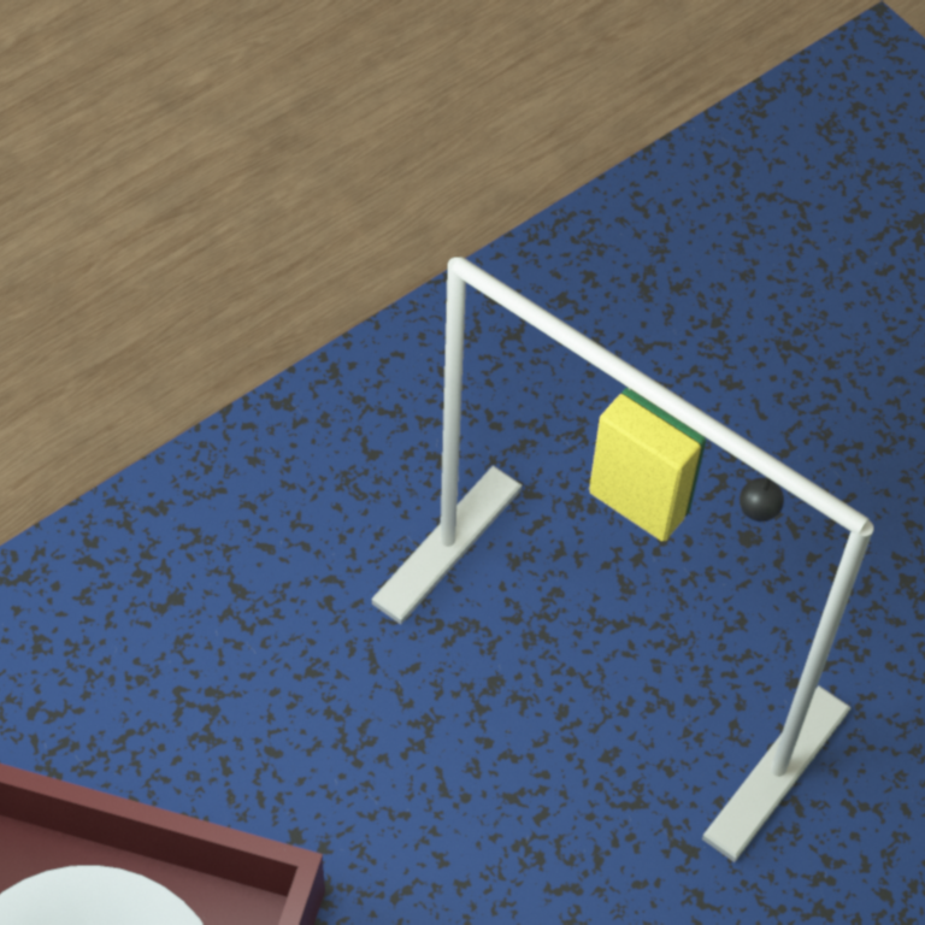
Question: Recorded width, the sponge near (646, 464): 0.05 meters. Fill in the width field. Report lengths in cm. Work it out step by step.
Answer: Real size ≈ 5.0 cm (given)
So the width is 5.0 cm.
